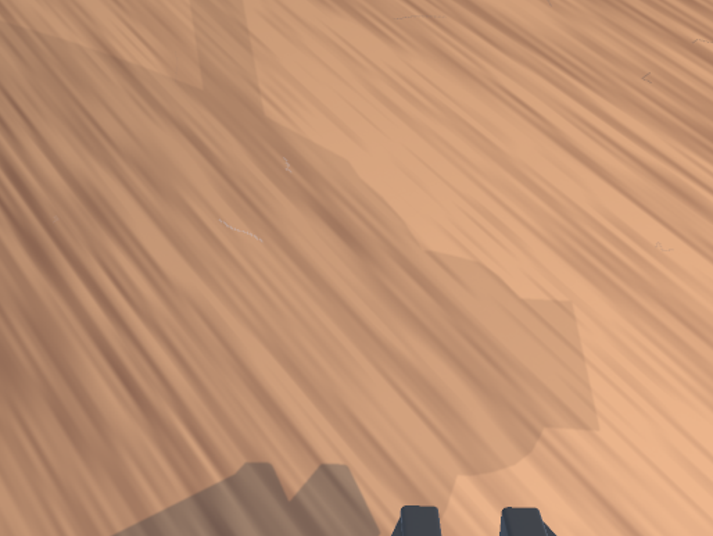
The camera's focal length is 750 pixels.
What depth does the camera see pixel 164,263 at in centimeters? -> 24.5 cm
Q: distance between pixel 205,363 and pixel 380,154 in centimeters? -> 9.4 cm
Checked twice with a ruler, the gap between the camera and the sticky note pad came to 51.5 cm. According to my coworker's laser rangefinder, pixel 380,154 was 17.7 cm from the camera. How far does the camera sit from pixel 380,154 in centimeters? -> 17.7 cm
